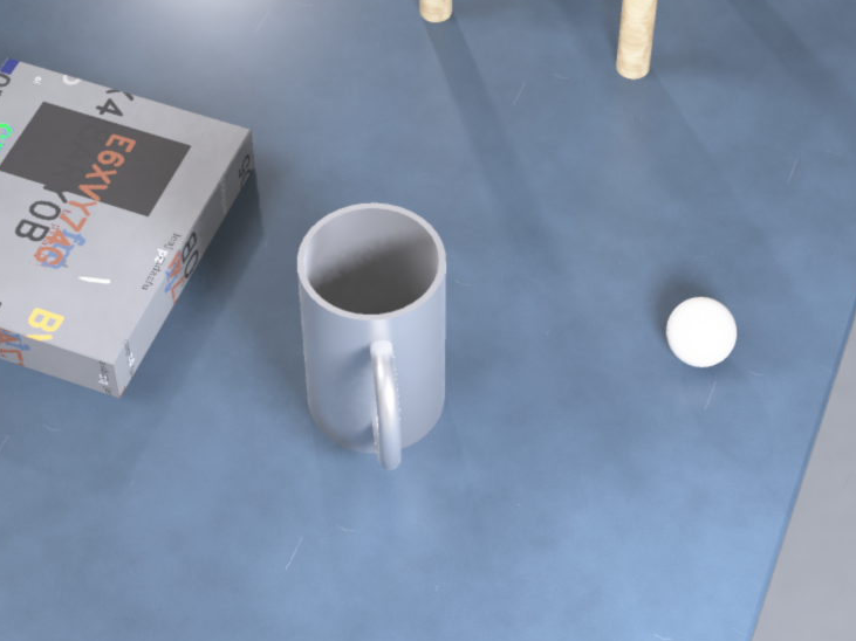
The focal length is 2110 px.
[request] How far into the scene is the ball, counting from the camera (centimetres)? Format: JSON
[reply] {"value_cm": 99.3}
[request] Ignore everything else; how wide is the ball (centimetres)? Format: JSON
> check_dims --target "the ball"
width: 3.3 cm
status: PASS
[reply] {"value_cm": 3.3}
